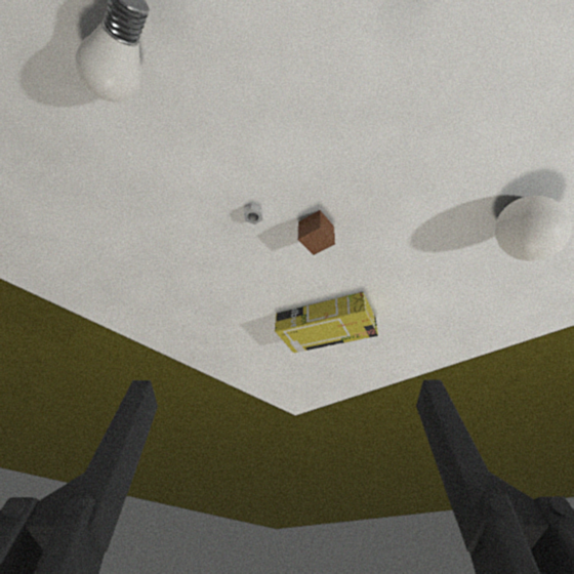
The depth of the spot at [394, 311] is 37 centimetres.
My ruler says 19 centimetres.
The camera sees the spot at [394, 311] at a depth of 19 centimetres.
